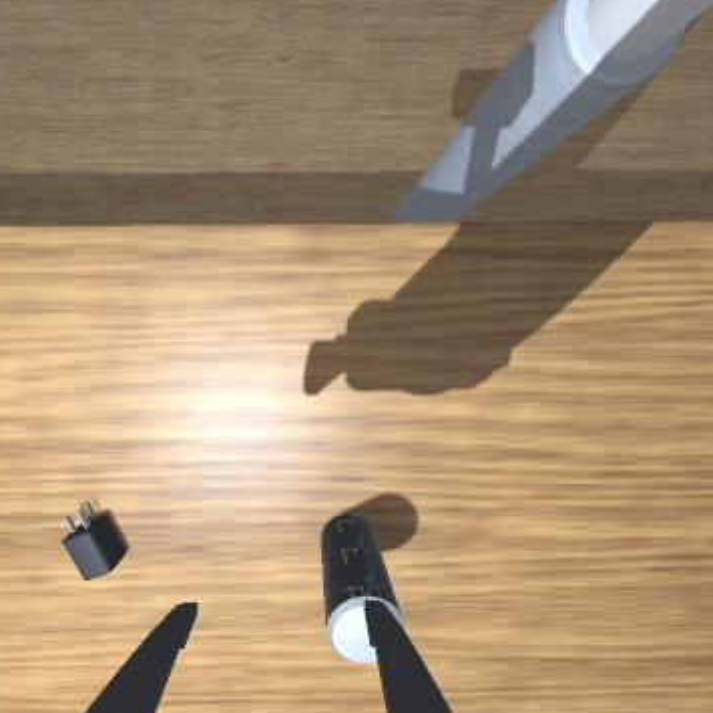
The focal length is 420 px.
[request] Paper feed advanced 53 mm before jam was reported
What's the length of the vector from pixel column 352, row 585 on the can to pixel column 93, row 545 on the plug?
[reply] Approximately 233 mm
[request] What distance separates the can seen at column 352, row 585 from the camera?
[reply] Approximately 262 mm
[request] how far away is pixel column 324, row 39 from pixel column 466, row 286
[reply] Approximately 1121 mm
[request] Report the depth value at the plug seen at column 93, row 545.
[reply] Approximately 313 mm
